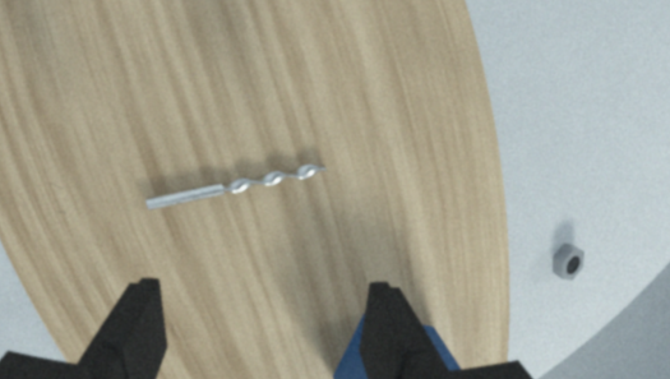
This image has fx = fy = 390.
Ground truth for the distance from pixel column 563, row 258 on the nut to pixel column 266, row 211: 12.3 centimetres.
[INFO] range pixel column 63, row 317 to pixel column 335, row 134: 12.1 centimetres
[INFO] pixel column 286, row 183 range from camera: 11.9 centimetres
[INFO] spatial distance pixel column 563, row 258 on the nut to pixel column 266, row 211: 12.3 centimetres
